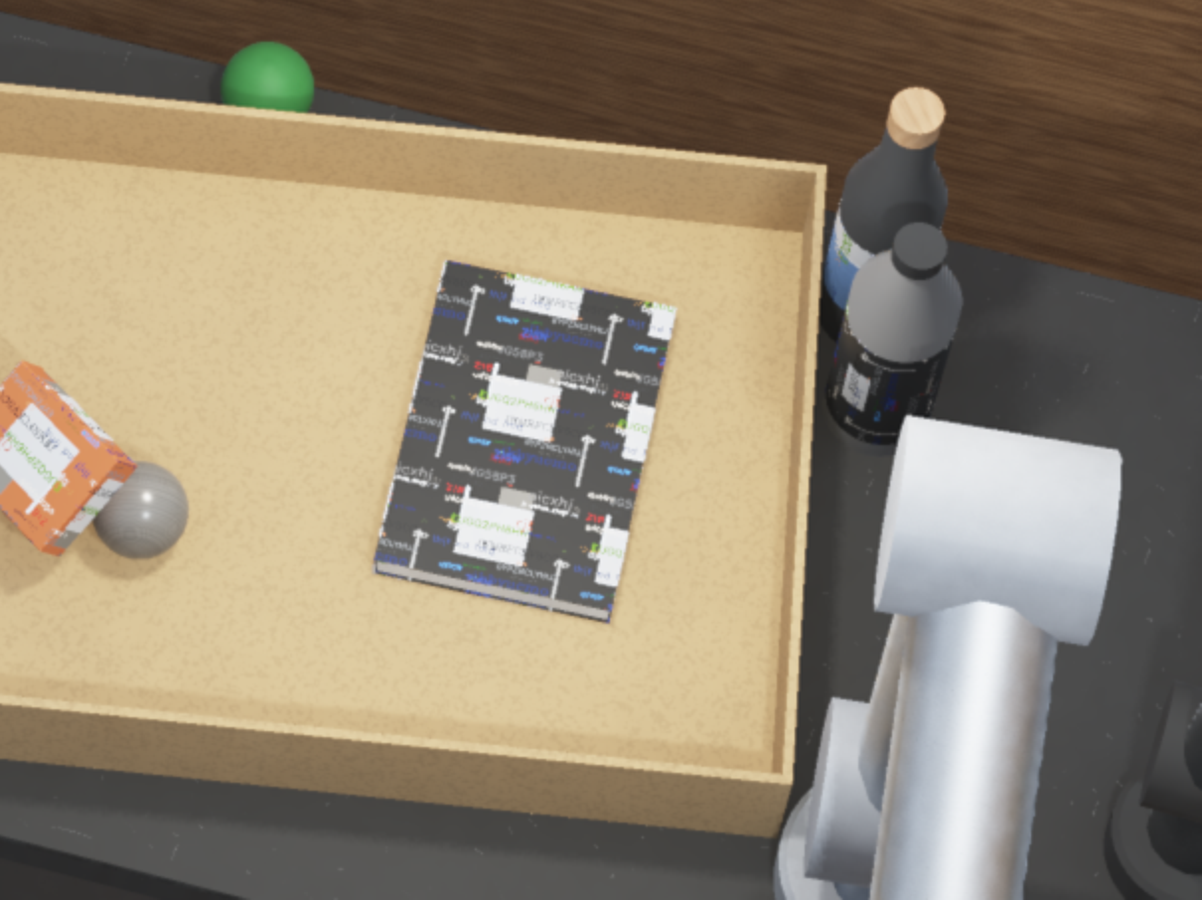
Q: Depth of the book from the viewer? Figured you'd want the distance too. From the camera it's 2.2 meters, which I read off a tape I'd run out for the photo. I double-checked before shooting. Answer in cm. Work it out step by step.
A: Depth = 220.0 cm (from the question)
So the depth is 220.0 cm.
